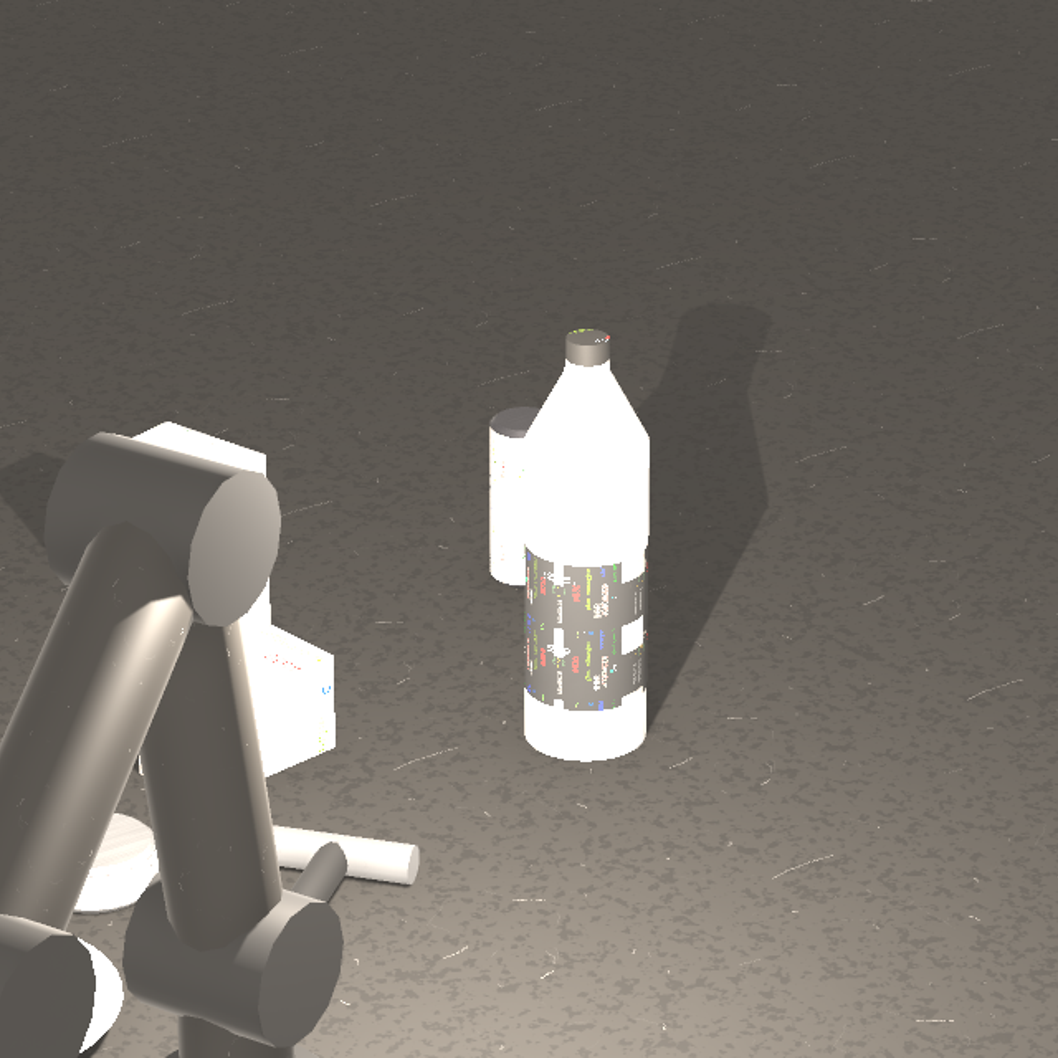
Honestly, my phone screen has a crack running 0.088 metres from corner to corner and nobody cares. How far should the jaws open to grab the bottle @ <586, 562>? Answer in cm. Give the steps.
Depth ≈ 314.1 cm
Opposite edges: (524, 544), (647, 544)
Span in pixels = 647 − 524 = 123 px
Focal length ≈ 4450 px
True span = depth × span in pixels ÷ focal length = 314.1 × 123 ÷ 4450 = 8.7 cm
